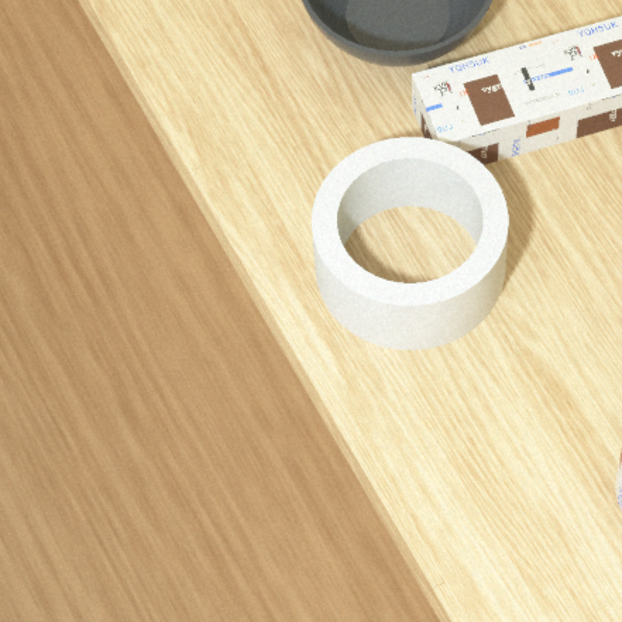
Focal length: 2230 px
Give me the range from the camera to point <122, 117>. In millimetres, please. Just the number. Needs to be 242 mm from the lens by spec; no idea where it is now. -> 2111
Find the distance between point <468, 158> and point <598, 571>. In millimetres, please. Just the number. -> 229
